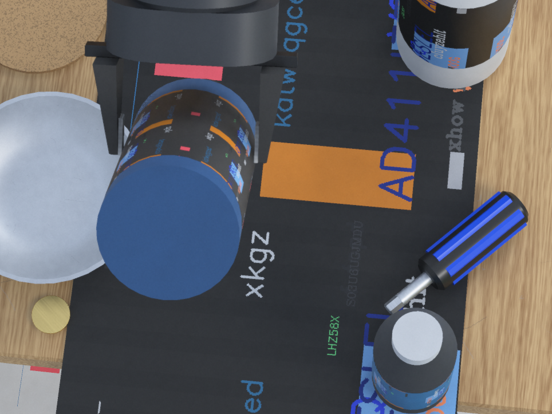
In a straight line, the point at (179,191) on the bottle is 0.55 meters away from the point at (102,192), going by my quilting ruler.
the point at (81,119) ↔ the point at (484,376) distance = 0.396 meters
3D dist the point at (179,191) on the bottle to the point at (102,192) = 0.55 meters
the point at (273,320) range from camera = 1.734 meters
